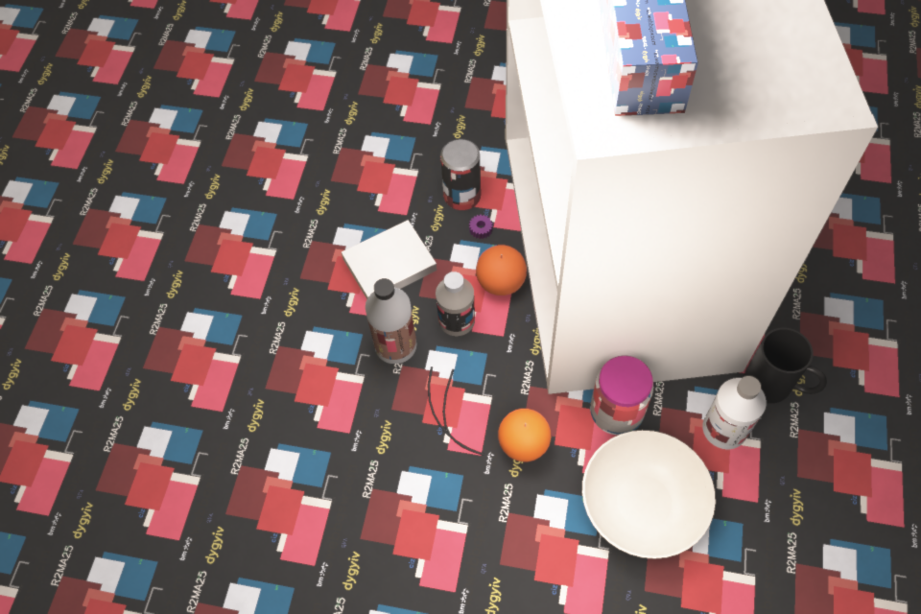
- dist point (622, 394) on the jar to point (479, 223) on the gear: 0.44 m.
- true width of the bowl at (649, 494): 0.19 m.
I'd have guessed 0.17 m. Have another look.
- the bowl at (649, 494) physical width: 0.19 m.
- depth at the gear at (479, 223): 1.62 m.
